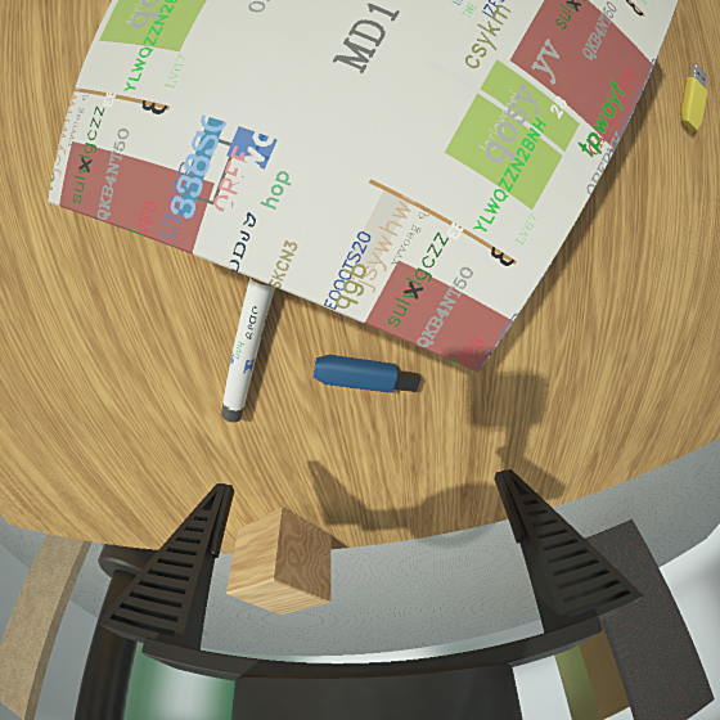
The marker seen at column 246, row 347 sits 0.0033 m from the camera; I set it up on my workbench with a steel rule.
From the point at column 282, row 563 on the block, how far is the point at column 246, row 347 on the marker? About 0.141 m
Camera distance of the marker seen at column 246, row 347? Roughly 0.152 m. The 0.0033 m figure must have the wrong number or unit.
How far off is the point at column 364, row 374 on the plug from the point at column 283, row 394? About 0.046 m
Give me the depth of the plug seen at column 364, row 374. About 0.163 m
